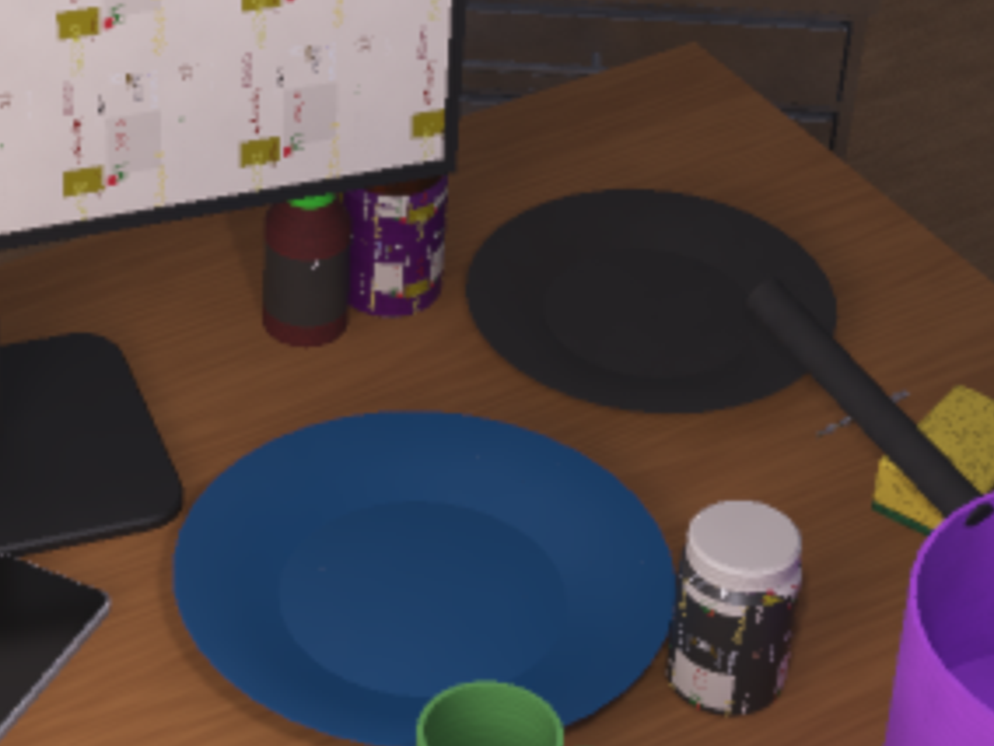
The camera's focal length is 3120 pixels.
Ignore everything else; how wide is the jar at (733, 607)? Edge to edge, the jar at (733, 607) spans 0.06 meters.
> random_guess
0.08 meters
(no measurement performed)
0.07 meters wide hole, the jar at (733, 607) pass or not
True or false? True
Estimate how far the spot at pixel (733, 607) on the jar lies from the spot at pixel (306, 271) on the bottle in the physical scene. Taking depth into account, the spot at pixel (306, 271) on the bottle and the spot at pixel (733, 607) on the jar are 0.36 meters apart.
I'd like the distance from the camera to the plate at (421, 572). The distance between the lens and the plate at (421, 572) is 1.64 meters.
